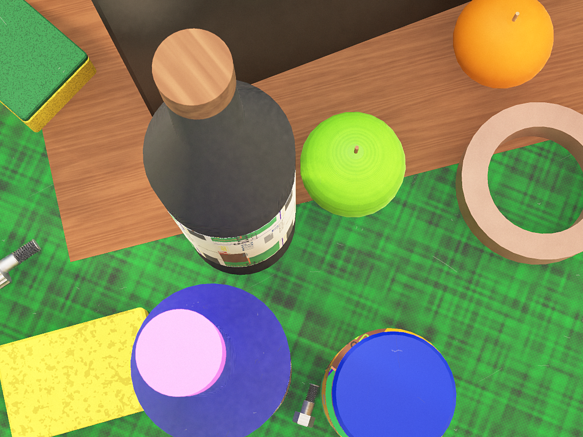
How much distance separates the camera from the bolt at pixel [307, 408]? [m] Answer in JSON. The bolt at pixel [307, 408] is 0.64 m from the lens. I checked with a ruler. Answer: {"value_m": 0.64}
